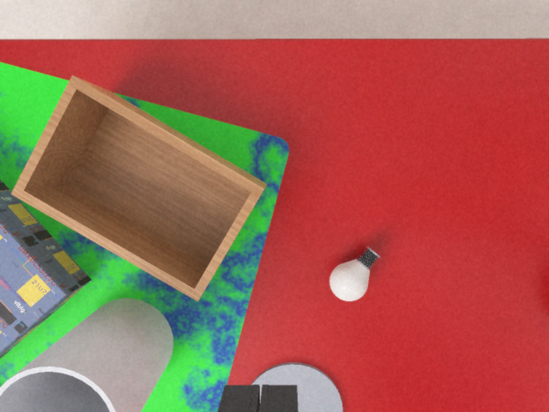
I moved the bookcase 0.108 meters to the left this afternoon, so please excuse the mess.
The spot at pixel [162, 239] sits 0.329 meters from the camera.
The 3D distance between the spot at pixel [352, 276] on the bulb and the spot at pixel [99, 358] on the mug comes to 0.185 meters.
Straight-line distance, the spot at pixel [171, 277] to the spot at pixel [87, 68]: 0.186 meters.
